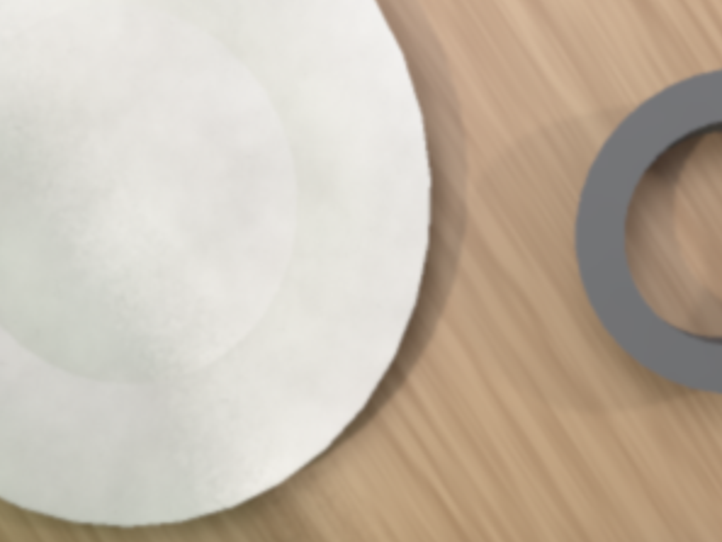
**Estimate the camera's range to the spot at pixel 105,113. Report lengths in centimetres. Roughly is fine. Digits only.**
30

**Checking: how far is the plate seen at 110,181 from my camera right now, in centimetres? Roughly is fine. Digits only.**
30

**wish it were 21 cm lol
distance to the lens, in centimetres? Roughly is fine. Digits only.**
30

